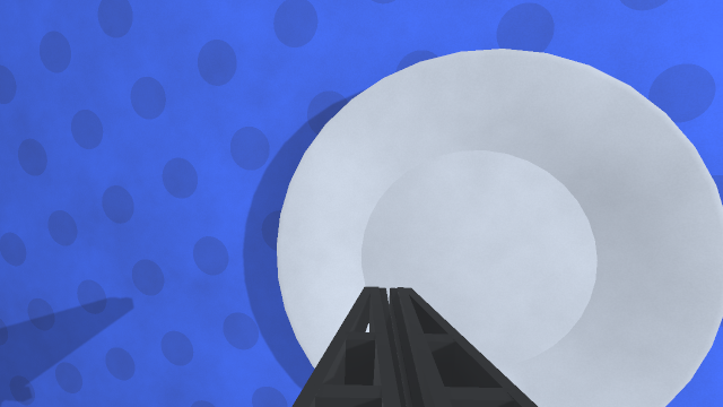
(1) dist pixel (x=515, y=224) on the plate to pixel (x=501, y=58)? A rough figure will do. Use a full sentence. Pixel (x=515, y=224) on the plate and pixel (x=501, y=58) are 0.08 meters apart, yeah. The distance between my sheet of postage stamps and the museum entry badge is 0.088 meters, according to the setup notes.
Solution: A string stretched from pixel (x=515, y=224) on the plate to pixel (x=501, y=58) would measure 0.08 meters.
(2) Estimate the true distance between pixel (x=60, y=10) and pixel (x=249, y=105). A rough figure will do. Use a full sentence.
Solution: Between pixel (x=60, y=10) and pixel (x=249, y=105), the distance is 0.14 meters.
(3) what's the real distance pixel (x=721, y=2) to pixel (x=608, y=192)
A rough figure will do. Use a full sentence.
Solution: The Euclidean distance from pixel (x=721, y=2) to pixel (x=608, y=192) measures 0.09 meters.
